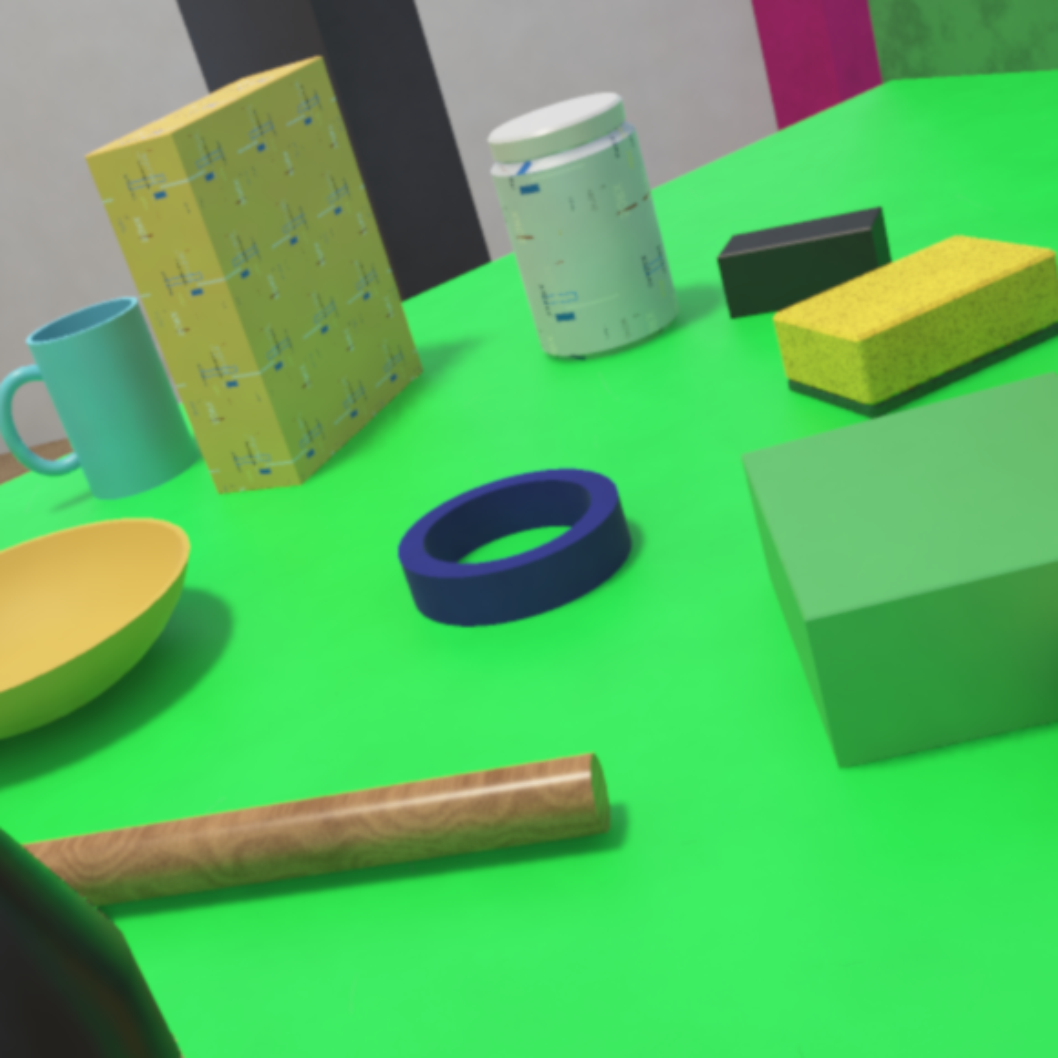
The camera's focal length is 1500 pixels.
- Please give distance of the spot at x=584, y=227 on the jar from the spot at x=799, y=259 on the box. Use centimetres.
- Approx. 12.1 cm.
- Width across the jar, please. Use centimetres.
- Approx. 8.2 cm.
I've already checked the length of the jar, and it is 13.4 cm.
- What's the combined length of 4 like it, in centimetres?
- 53.6 cm.
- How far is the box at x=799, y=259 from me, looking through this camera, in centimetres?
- Approx. 77.7 cm.
